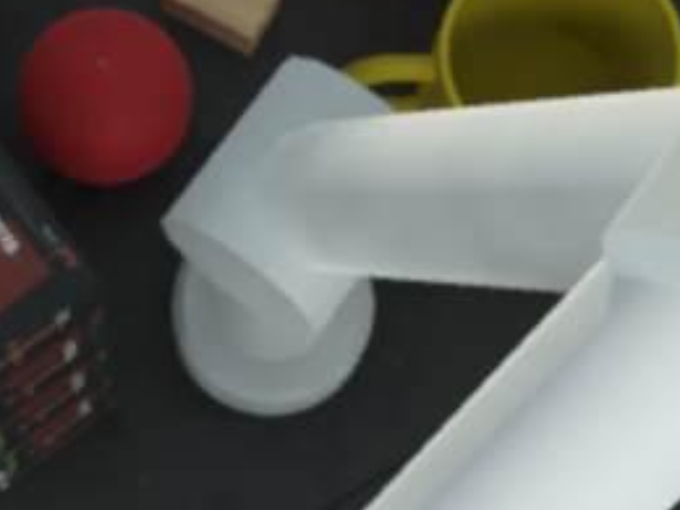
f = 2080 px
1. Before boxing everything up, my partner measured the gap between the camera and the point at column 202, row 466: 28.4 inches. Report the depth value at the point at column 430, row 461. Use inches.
Approx. 15.6 inches
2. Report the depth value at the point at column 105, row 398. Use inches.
Approx. 27.5 inches
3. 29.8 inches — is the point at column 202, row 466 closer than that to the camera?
Yes
